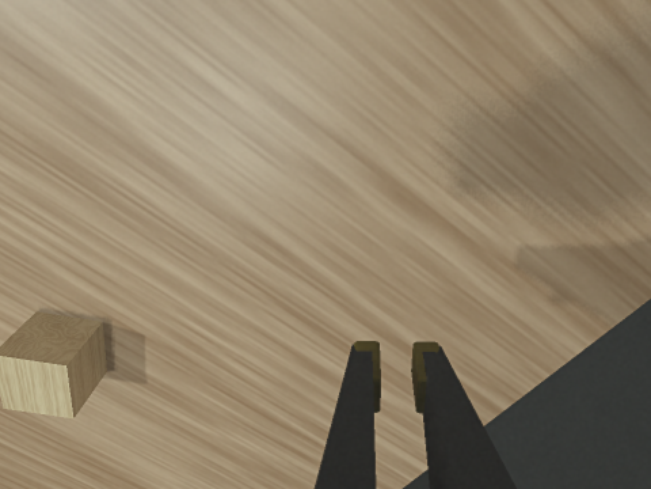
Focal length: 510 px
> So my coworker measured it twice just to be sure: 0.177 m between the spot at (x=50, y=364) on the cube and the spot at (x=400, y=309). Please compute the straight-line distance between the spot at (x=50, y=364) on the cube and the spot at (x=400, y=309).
0.177 m
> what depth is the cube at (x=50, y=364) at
approximately 0.26 m
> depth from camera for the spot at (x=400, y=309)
approximately 0.268 m
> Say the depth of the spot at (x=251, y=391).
approximately 0.306 m
